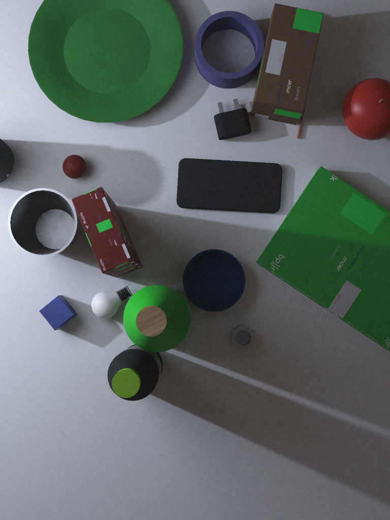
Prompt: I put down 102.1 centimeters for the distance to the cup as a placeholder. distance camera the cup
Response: about 106 centimeters

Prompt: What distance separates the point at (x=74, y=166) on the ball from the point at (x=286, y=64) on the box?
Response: about 30.9 centimeters

